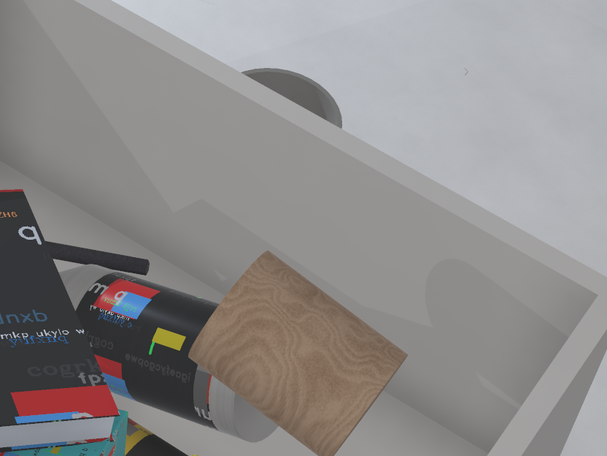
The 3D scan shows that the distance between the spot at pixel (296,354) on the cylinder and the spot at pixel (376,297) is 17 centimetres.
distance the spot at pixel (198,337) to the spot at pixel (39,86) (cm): 26.5
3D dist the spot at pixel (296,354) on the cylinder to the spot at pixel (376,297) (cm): 17
